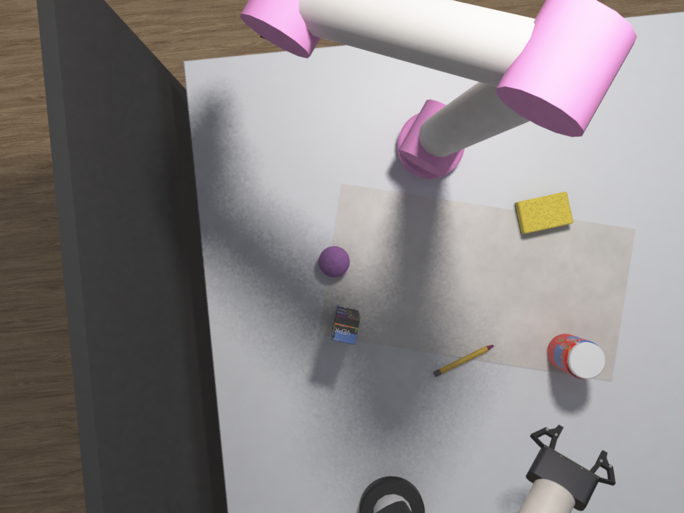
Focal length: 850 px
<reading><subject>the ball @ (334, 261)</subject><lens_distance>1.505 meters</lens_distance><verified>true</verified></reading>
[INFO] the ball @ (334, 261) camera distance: 1.505 meters
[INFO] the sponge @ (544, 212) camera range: 1.528 meters
